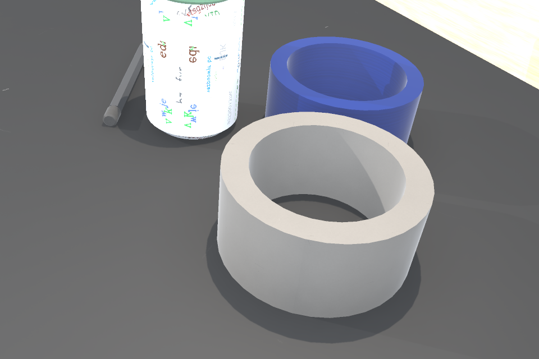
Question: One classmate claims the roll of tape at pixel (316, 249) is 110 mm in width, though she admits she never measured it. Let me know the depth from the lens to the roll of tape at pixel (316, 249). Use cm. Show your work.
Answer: Real span ≈ 9.4 cm
Opposite edges: (219, 195), (421, 234)
Apparent span = √((421 - 219)² + (234 - 195)²) = 206 px
Focal length ≈ 570 px
Distance = focal length · real span / apparent span = 570 · 9.4 / 206 = 26.0 cm
